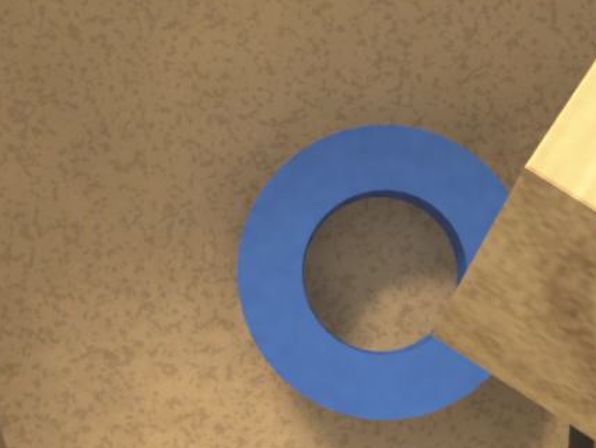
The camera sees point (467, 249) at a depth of 26 centimeters.
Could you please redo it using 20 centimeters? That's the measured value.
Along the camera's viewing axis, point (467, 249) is 20 centimeters out.
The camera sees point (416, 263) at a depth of 21 centimeters.
